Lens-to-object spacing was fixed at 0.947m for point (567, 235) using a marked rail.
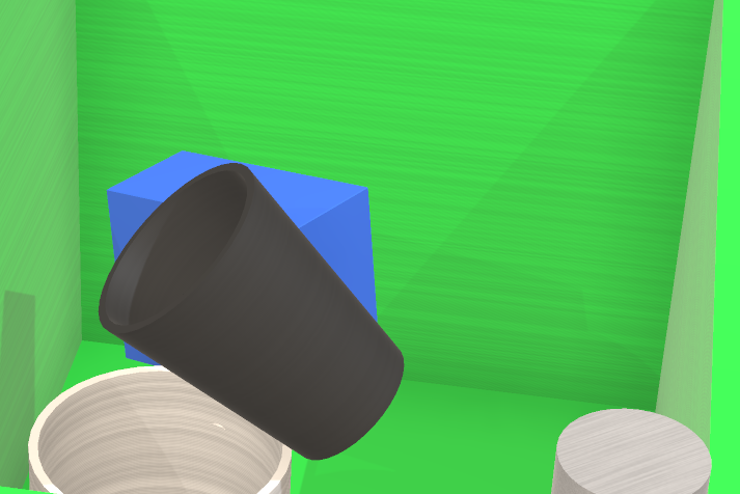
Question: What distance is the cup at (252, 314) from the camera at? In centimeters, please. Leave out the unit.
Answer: 71.6

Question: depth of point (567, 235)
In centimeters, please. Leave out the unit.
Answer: 94.7

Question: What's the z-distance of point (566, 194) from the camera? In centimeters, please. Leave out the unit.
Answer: 93.7

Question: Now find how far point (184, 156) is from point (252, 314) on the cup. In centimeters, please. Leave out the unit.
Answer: 14.6

